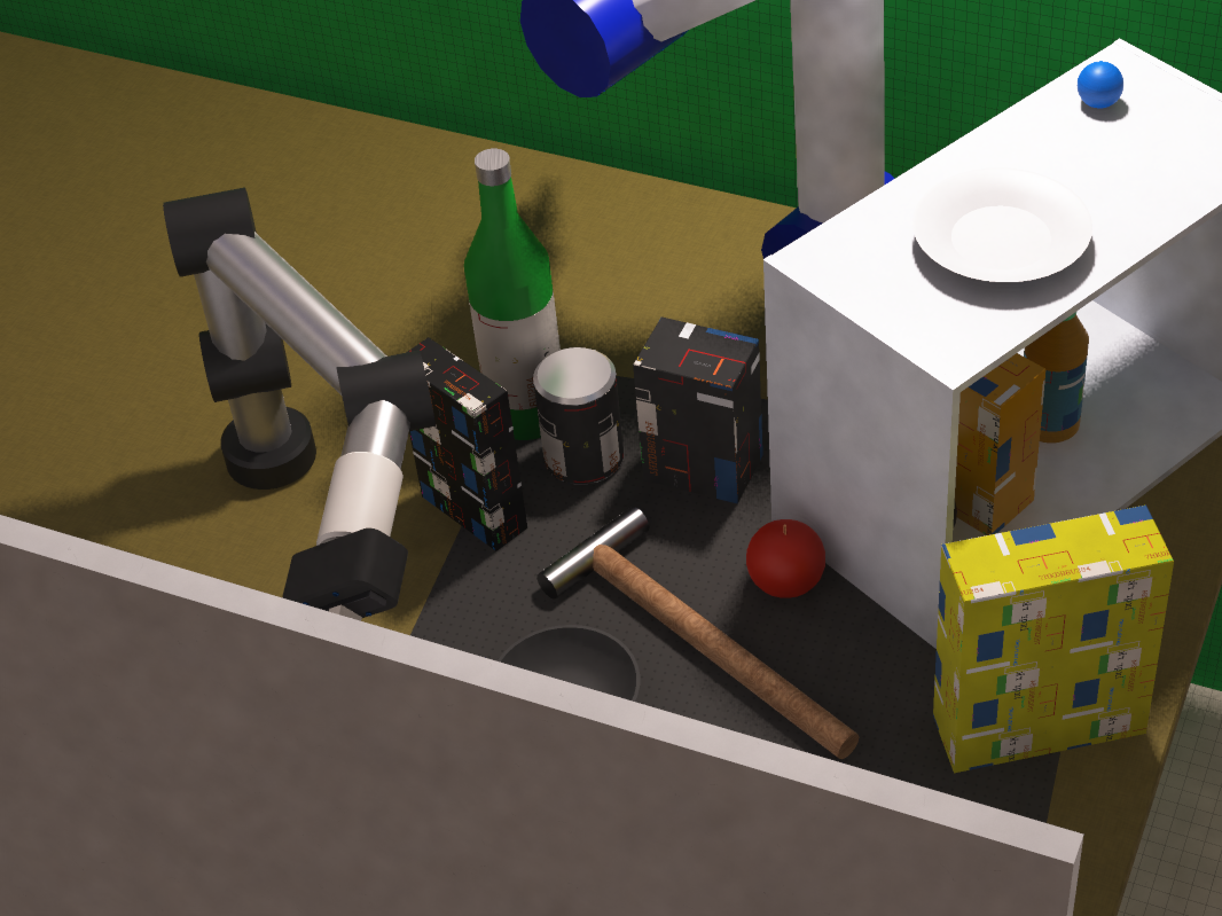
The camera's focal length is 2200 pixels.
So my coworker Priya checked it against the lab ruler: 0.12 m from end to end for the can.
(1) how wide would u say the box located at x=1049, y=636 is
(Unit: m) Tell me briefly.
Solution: 0.17 m wide.
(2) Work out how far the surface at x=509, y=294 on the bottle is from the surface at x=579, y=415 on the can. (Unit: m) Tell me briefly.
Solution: I get 0.12 m.
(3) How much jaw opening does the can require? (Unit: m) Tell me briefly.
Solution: 0.07 m wide.
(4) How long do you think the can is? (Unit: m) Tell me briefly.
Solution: 0.12 m end to end.
